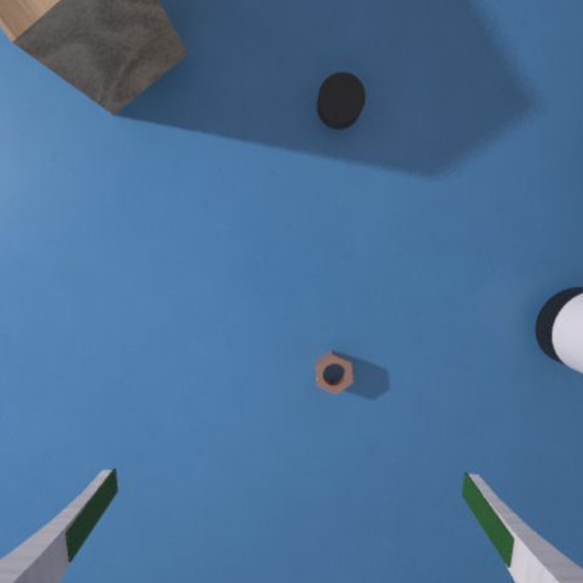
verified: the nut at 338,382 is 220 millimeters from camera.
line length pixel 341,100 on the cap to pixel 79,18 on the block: 111 millimeters
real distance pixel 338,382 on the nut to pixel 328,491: 71 millimeters
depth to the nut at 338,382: 220 millimeters
